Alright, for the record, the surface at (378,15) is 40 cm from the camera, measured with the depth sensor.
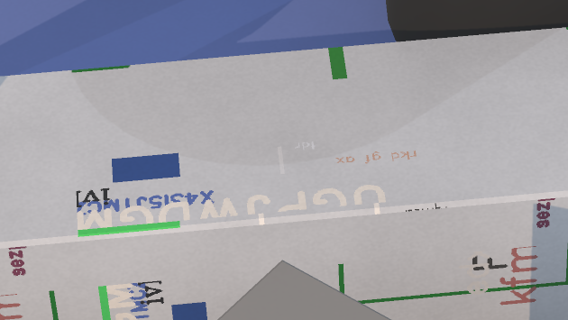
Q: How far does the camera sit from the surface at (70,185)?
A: 34 cm.
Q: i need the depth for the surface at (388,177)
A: 34 cm.
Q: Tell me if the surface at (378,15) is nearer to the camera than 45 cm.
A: Yes.
